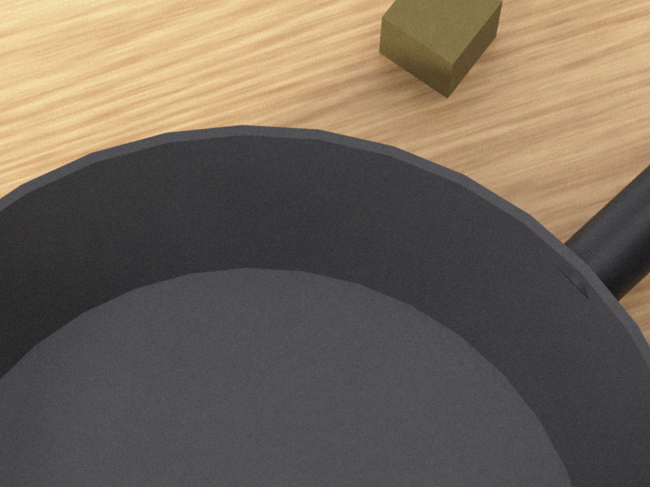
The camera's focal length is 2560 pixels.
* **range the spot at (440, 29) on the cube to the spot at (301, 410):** 11.6 cm
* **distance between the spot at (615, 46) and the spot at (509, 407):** 11.7 cm
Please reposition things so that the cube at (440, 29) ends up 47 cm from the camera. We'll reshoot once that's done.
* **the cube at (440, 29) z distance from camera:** 73 cm
